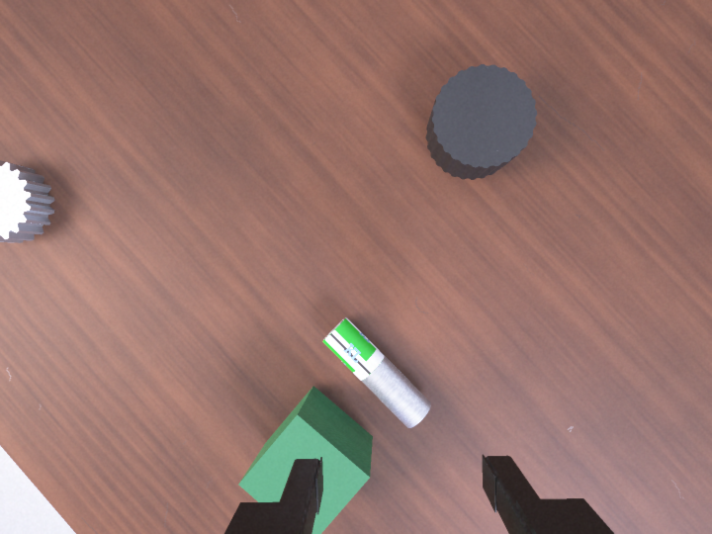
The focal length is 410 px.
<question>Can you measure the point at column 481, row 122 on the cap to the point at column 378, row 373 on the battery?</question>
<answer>5.3 inches</answer>
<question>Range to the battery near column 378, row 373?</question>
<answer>8.3 inches</answer>
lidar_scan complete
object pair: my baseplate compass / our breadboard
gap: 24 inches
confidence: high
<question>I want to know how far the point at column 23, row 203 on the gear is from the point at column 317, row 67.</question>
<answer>7.1 inches</answer>
